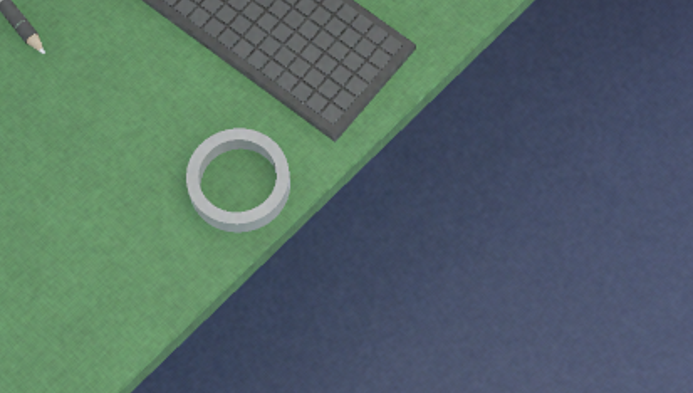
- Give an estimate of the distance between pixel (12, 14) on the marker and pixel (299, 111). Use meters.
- around 0.31 m
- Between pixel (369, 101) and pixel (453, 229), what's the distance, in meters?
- around 0.85 m
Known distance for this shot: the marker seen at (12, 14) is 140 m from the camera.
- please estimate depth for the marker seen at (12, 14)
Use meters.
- I think there's been a mix-up: it looks like 2 m, not 140 m.
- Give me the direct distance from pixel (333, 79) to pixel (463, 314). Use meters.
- around 0.85 m
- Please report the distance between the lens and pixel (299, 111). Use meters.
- around 1.96 m
